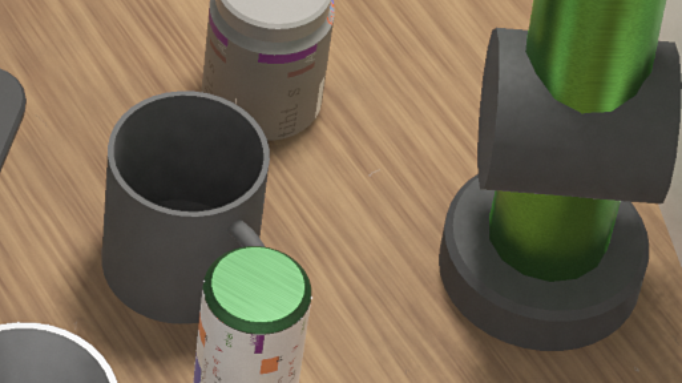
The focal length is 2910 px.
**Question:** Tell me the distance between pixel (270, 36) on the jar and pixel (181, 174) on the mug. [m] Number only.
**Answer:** 0.09

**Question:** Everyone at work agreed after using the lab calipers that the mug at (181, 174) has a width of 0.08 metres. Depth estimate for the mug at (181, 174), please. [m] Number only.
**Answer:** 1.56

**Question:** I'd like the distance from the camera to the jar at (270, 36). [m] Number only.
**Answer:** 1.54

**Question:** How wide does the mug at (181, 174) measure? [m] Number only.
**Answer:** 0.08

